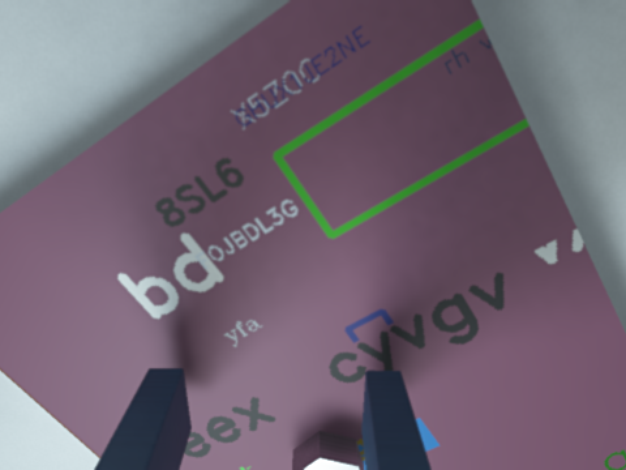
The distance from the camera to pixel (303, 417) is 14 centimetres.
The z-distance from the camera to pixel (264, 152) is 10.8 centimetres.
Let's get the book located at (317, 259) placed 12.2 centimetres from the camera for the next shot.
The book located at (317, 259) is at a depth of 11.9 centimetres.
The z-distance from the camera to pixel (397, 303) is 12.4 centimetres.
